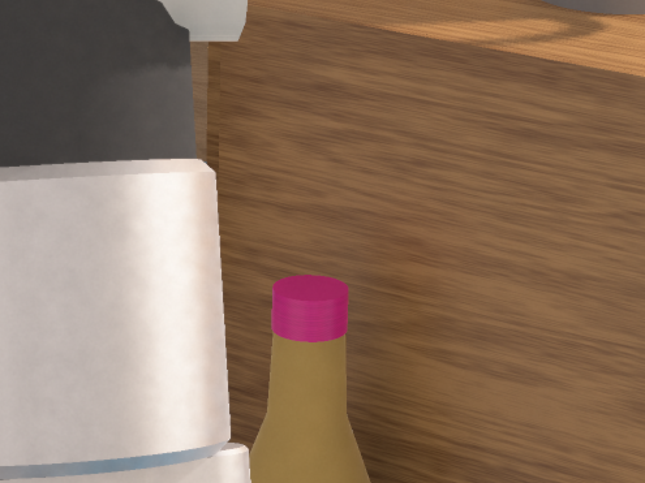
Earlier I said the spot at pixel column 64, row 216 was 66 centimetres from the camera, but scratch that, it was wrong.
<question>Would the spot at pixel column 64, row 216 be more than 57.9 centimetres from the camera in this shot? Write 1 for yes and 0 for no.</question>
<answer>0</answer>
